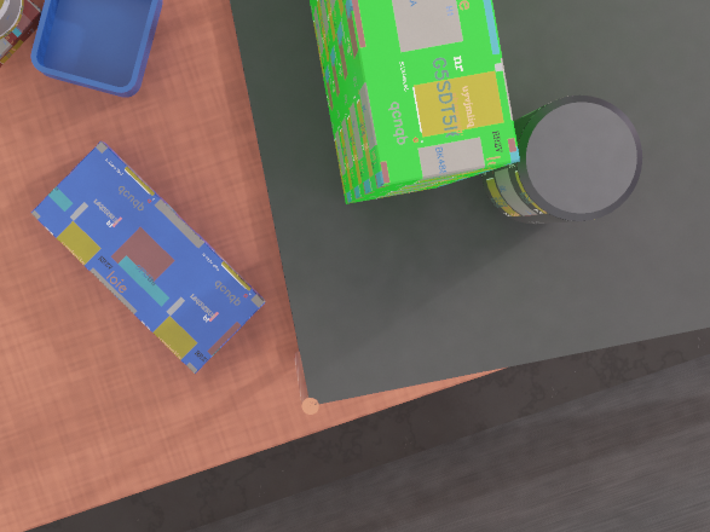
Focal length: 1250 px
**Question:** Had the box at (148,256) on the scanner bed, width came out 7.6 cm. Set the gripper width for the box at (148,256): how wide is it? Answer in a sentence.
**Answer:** For the box at (148,256), the width is 7.6 cm.

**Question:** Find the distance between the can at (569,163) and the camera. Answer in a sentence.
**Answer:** Measured from the camera, the can at (569,163) is 56.5 cm away.

